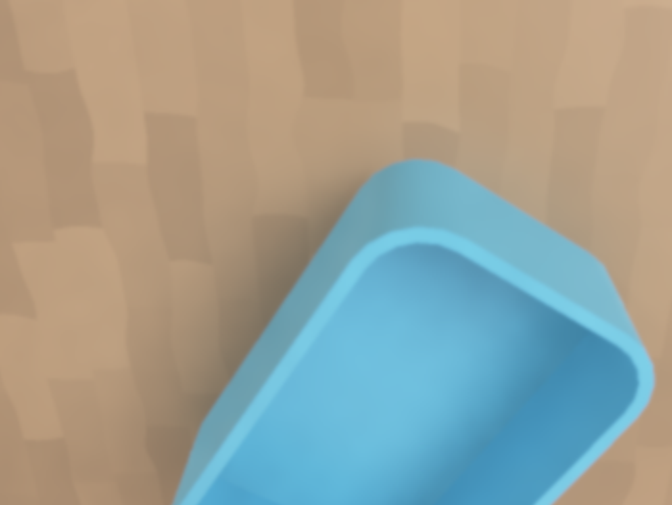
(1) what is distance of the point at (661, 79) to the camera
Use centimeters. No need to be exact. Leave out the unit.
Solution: 15
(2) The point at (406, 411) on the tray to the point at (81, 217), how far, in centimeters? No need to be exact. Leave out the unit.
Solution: 9
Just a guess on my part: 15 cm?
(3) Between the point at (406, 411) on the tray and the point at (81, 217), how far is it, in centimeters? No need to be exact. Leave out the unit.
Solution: 9
